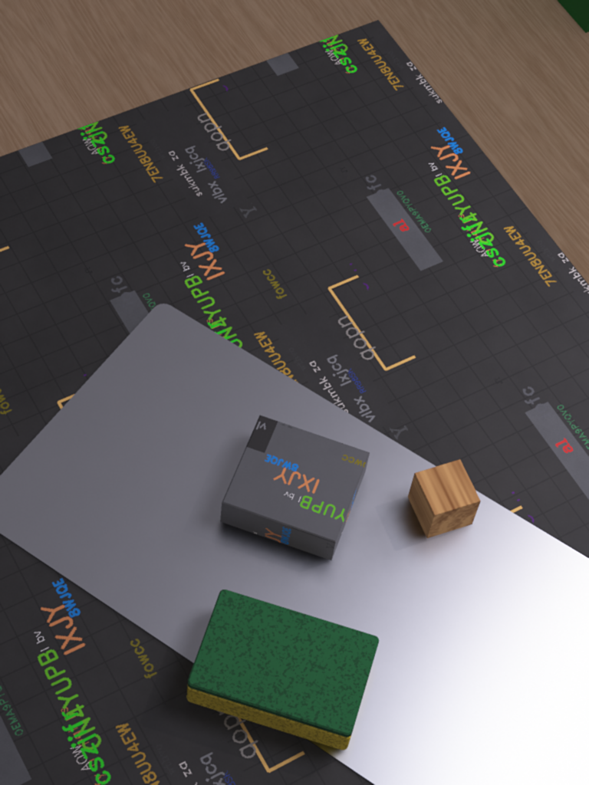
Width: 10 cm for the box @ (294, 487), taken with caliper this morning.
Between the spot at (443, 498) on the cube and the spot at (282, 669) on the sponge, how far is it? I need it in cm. 20.2
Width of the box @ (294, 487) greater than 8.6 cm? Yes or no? Yes
